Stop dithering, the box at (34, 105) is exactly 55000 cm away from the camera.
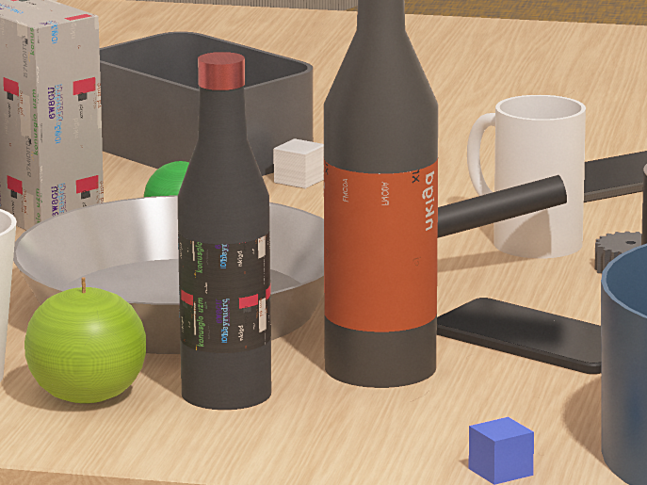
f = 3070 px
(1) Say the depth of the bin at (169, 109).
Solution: 249 cm
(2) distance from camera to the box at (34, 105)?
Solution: About 232 cm, going by the photo. Is 55000 cm a typo?
